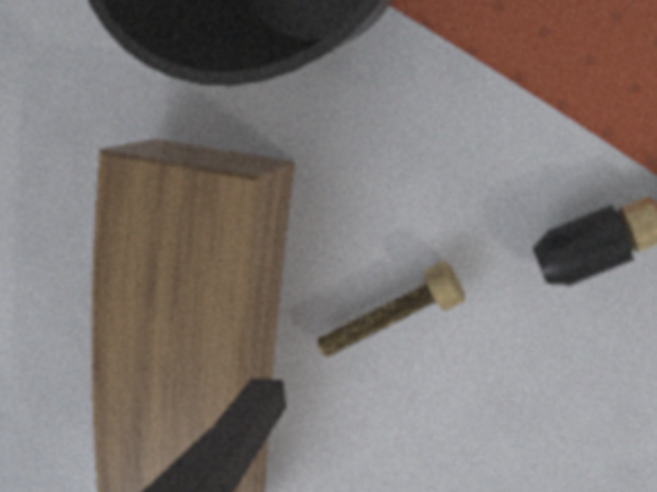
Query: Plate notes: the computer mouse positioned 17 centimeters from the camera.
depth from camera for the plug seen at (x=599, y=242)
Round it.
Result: approximately 20 centimeters
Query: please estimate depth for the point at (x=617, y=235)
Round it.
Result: approximately 20 centimeters
